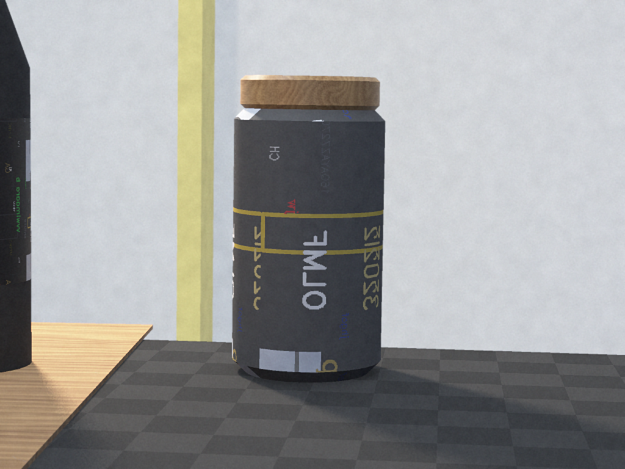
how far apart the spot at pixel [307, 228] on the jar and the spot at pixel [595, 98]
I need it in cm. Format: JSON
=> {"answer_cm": 311.7}
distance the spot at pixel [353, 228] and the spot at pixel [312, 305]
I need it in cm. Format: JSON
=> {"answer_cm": 3.9}
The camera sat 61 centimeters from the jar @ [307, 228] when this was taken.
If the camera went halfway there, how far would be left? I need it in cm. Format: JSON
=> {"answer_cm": 30.5}
